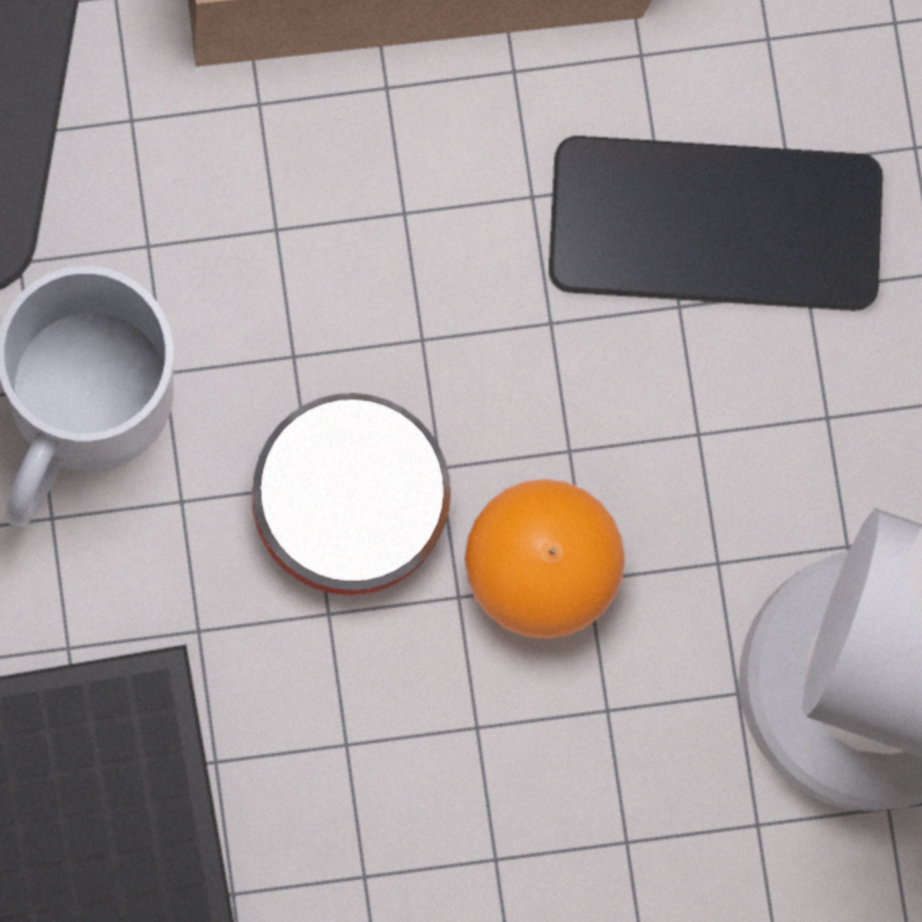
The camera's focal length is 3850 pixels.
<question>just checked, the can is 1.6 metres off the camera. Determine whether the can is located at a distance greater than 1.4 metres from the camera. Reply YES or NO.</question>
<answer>YES</answer>
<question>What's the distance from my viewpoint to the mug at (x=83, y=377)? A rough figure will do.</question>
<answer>1.6 metres</answer>
